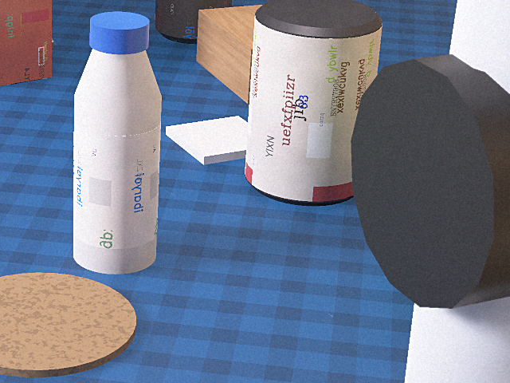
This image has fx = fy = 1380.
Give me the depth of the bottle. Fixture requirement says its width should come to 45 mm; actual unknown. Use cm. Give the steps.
Actual size: about 4.4 cm
Endpoints: (74, 142), (159, 143)
Size in the image = sqrt((159 - 74)^2 + (143 - 142)^2) = 85 px
Distance from the camera = focal length * actual size / size in the image = 1380 * 4.4 / 85 = 71.4 cm
